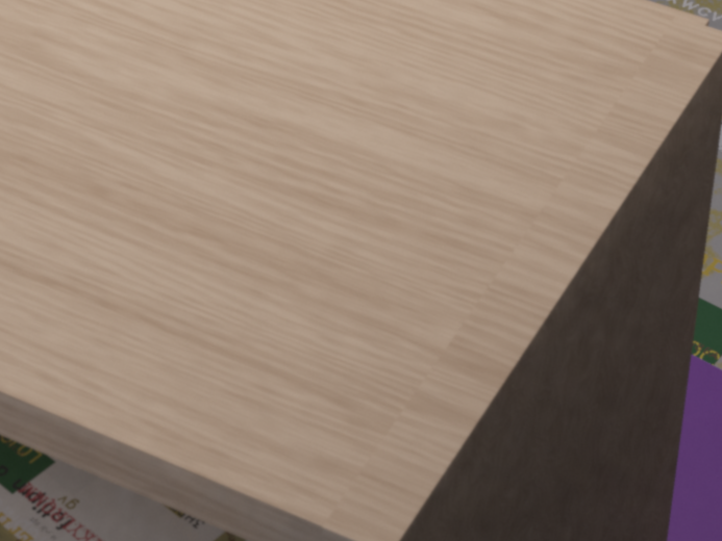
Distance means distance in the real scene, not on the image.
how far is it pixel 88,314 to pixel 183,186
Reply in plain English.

That's roughly 4.8 centimetres.

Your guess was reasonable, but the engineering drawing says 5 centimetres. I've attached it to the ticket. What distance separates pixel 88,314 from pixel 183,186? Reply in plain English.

No need to estimate: it's 5 centimetres.

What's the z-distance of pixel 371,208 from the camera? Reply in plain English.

The camera is 59.9 centimetres from pixel 371,208.

